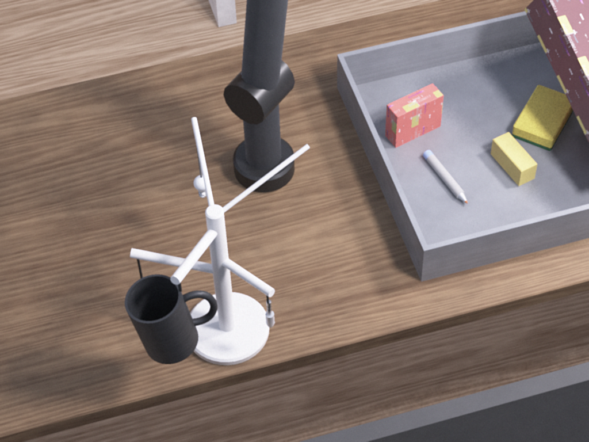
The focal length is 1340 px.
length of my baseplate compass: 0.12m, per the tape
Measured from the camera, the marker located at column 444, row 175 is 2.02m away.
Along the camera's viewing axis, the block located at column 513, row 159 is 2.01m out.
